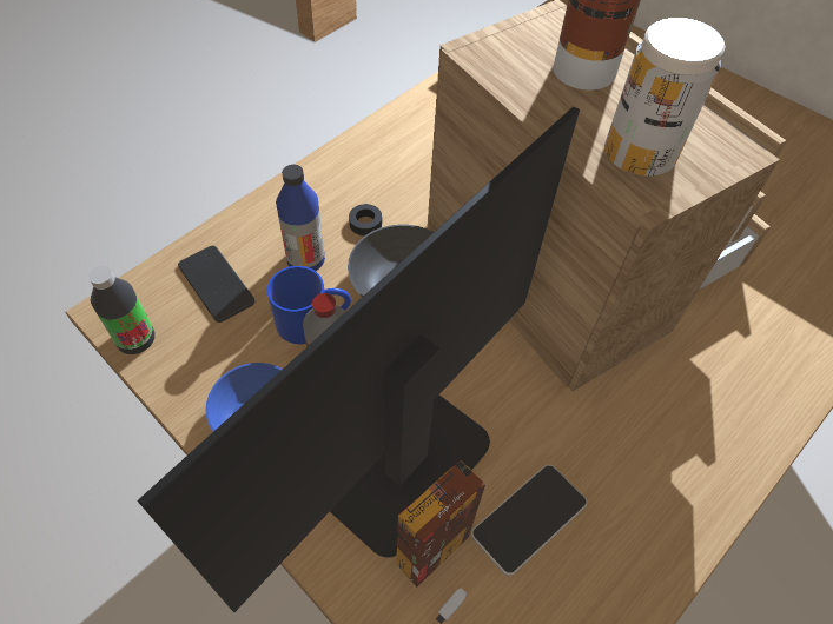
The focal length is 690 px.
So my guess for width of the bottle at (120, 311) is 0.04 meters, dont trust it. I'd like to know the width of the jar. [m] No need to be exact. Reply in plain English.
Maybe 0.08 meters.
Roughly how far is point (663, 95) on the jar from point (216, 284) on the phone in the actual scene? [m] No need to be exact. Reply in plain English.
Looks like 0.69 meters.
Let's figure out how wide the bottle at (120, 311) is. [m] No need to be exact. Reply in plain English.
I'd say 0.05 meters.
